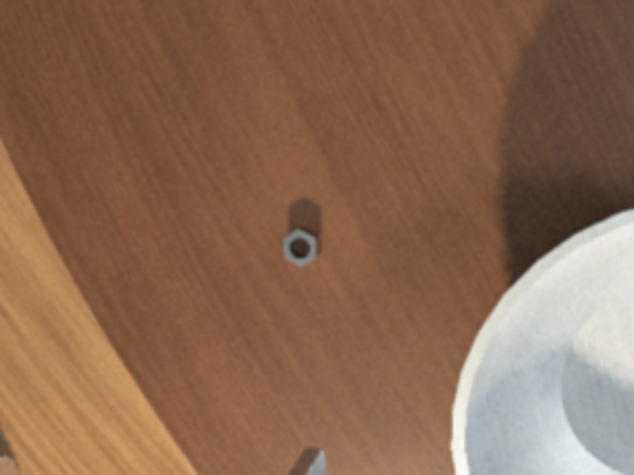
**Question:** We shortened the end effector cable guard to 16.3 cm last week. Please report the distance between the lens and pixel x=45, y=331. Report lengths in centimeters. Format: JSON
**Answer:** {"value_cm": 25}

